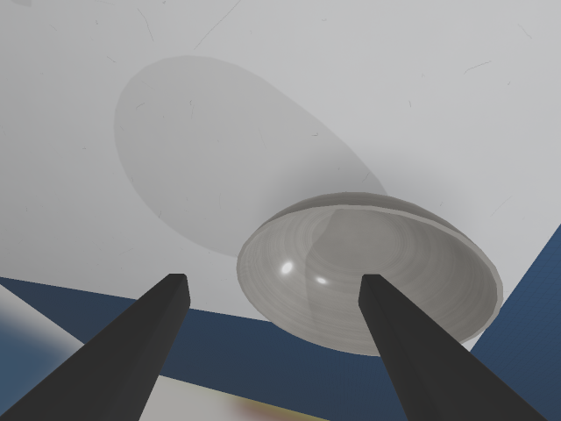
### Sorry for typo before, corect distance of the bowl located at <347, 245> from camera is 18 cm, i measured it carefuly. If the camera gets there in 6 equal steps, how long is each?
That would be 3 cm.

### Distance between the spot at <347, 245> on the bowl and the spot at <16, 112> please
Straight line: 26.3 cm.

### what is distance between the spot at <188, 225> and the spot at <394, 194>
It comes to 16.6 cm.

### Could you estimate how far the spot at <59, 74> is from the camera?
It's 15.2 cm away.

